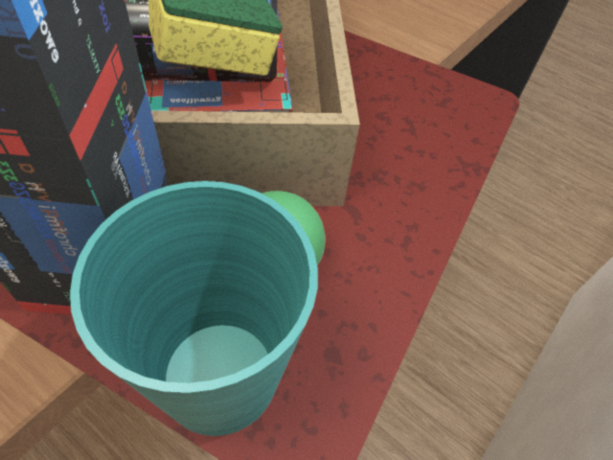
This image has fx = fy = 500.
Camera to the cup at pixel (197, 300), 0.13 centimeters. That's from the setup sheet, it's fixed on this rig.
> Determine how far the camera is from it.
Roughly 26 centimeters. The 0.13 centimeters figure must have the wrong number or unit.
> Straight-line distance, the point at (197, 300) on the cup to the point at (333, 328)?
8 centimeters
